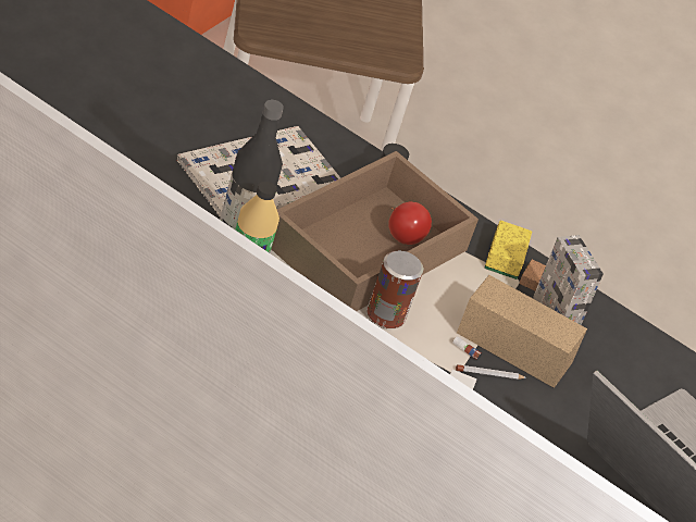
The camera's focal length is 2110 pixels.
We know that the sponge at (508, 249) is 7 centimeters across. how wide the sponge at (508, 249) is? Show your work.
Actual size = 7.0 cm (as stated)
No estimate is needed, so the answer is 7.0 cm.
